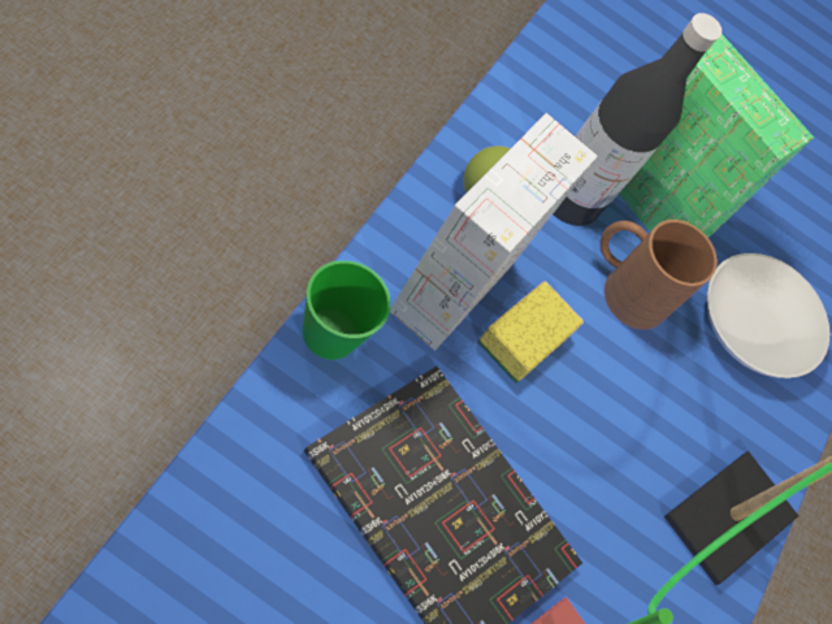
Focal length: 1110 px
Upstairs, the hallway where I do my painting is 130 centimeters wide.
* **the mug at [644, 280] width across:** 11.3 centimeters
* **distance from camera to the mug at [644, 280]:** 115.7 centimeters
